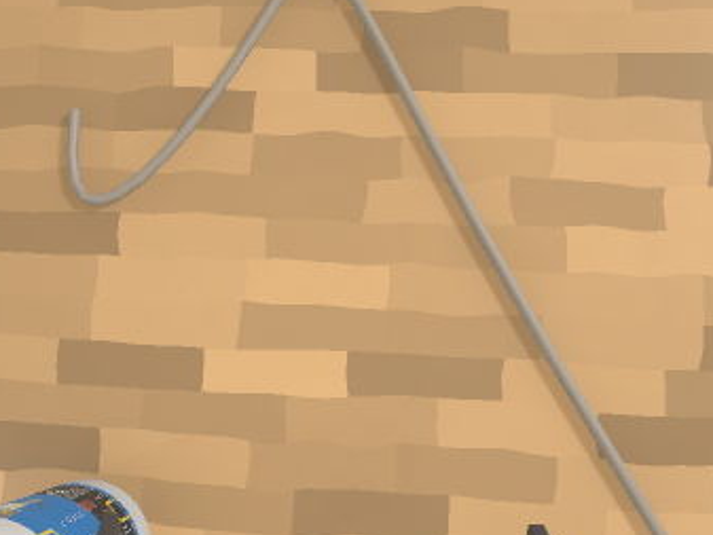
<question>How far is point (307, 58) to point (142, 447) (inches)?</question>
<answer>7.1 inches.</answer>
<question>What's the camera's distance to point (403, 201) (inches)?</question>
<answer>12.9 inches.</answer>
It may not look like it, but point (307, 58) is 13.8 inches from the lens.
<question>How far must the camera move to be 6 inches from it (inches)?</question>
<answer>7.8 inches.</answer>
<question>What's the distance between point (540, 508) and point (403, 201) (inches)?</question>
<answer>5.5 inches.</answer>
